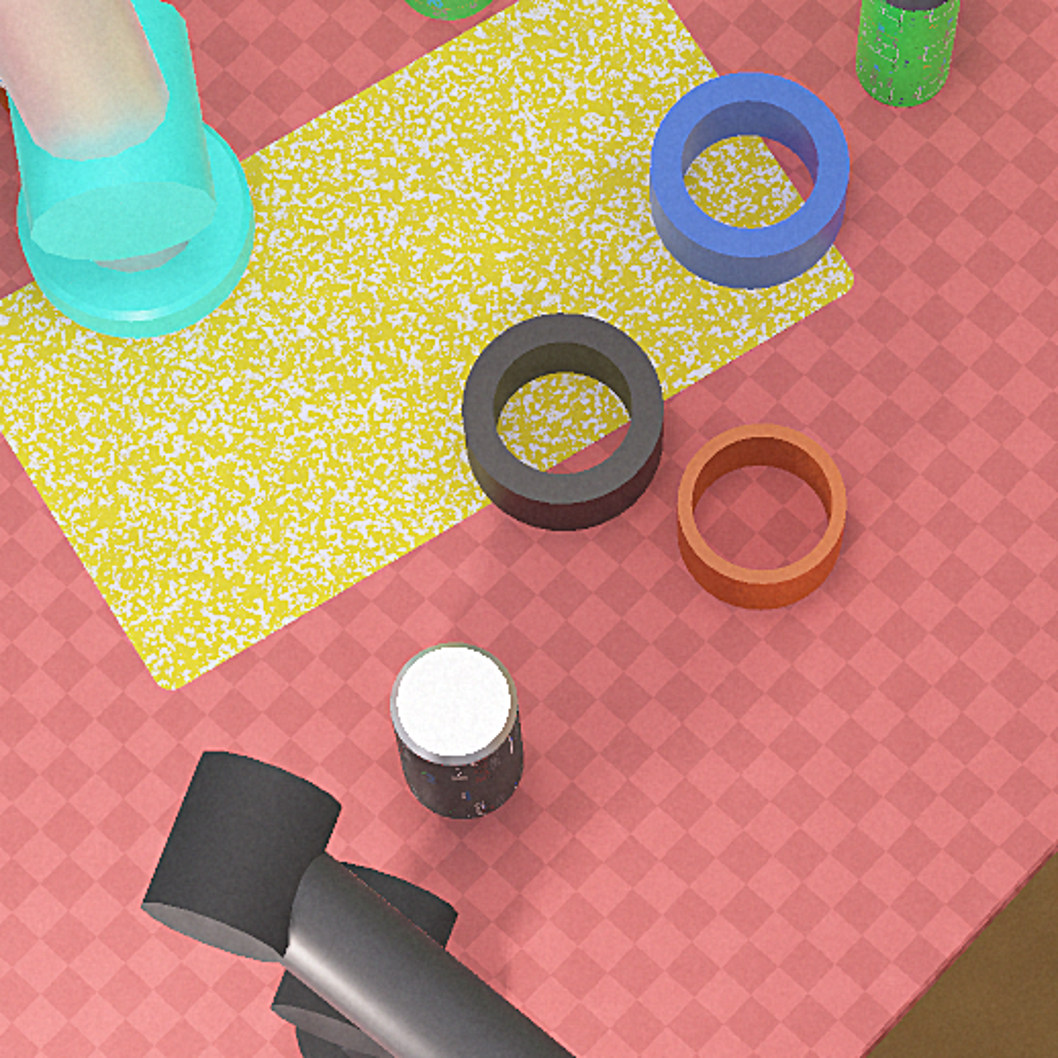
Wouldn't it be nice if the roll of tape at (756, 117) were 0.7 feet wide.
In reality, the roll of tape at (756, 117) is 0.4 feet wide.
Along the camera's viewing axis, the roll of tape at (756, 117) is 7.7 feet out.
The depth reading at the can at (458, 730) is 7.1 feet.
